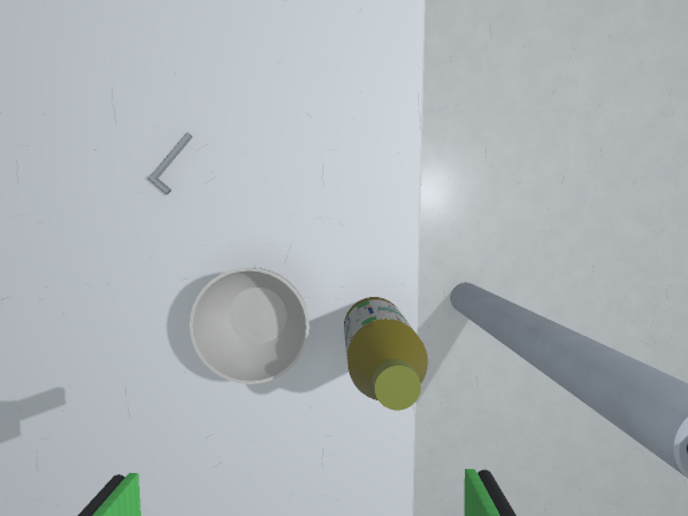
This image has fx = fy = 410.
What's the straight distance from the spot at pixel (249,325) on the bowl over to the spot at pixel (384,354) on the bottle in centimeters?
17.4 cm

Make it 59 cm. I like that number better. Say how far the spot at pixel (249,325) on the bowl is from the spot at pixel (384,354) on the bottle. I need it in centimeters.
17.4 cm

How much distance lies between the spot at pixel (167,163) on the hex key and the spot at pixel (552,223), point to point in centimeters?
112.6 cm

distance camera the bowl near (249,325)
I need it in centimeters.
41 cm

